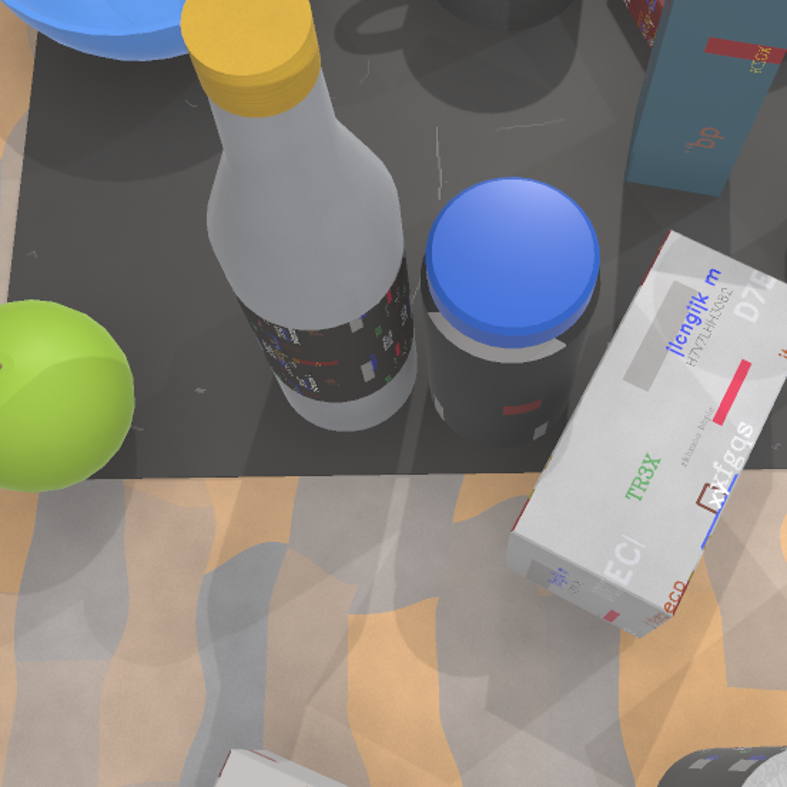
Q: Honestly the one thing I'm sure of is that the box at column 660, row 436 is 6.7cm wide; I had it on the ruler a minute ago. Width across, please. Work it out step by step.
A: Physical size ≈ 6.7 cm, as given
There's nothing to calculate: the width is 6.7 cm.
